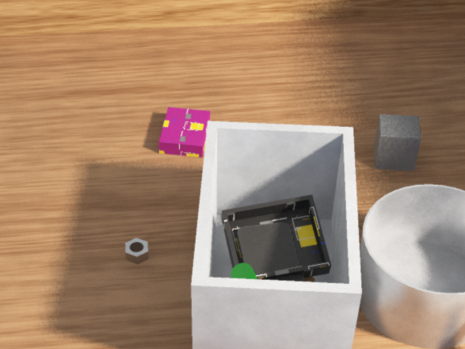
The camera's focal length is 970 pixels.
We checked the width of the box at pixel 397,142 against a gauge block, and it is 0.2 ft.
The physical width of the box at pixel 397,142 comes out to 0.2 ft.
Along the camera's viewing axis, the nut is 4.1 ft out.
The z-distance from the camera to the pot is 4.1 ft.
